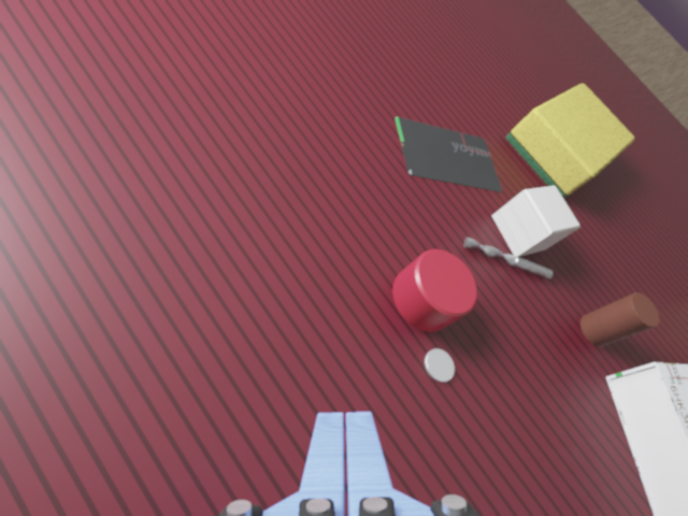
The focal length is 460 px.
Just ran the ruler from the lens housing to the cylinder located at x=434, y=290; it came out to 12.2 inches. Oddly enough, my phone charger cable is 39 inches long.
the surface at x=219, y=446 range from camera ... 9.5 inches.
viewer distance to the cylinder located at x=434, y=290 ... 12.2 inches.
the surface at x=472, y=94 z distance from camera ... 20.4 inches.
